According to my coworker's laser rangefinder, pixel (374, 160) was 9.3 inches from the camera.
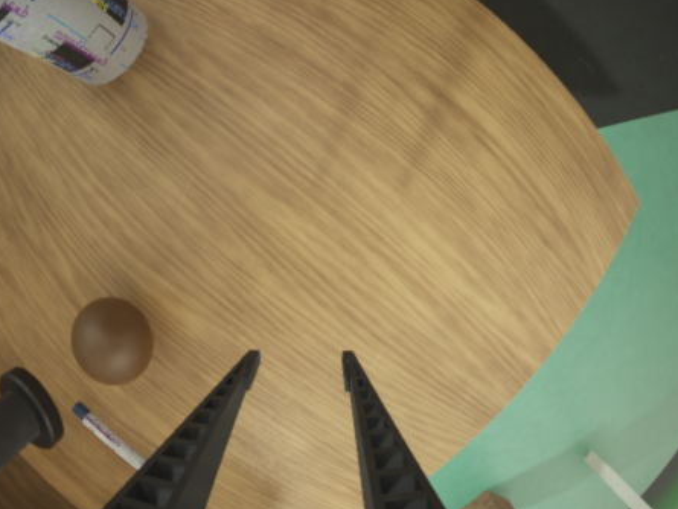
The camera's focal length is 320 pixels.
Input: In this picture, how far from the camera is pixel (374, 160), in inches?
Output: 9.3 inches
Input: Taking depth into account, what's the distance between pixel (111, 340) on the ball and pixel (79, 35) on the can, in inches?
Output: 8.9 inches
